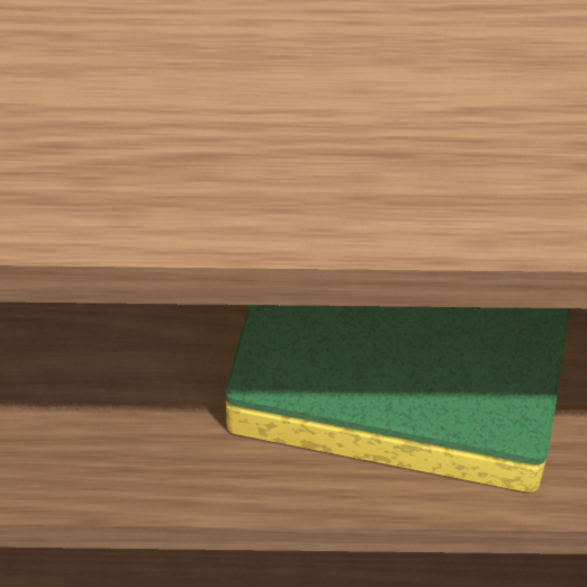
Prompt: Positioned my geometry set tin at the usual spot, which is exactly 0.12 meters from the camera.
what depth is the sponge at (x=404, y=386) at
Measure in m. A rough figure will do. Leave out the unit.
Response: 0.52

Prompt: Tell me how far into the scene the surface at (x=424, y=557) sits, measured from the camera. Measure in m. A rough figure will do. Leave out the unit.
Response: 0.66

